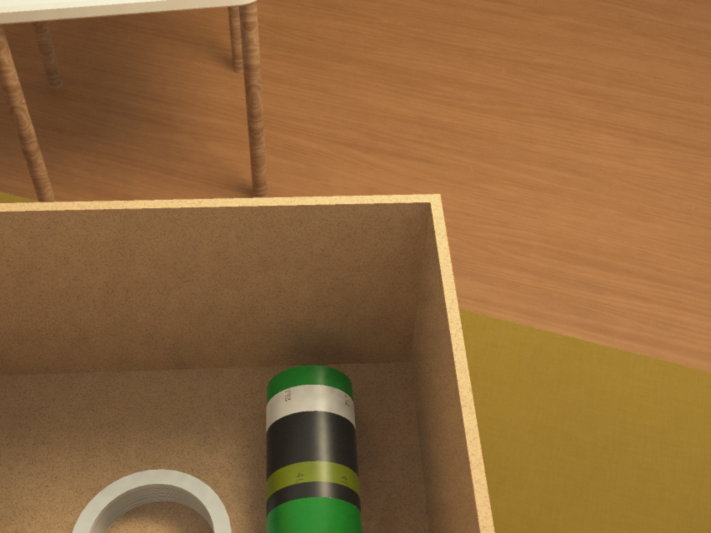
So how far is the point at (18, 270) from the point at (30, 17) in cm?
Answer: 93
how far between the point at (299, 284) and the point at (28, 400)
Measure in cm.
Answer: 21
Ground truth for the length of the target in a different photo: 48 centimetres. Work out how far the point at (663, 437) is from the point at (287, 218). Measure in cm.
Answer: 31
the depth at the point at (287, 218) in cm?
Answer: 57
